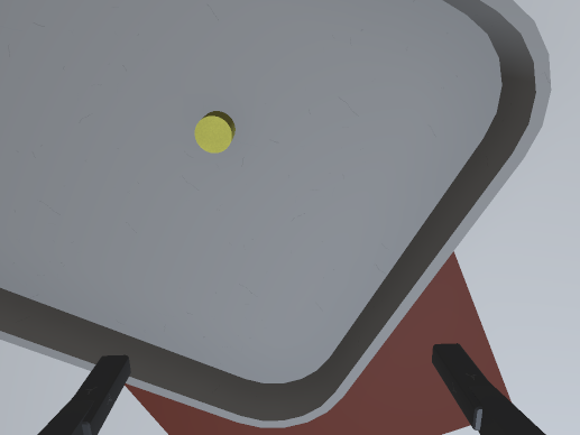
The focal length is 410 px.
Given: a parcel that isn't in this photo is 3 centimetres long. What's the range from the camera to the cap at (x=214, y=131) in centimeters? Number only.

20

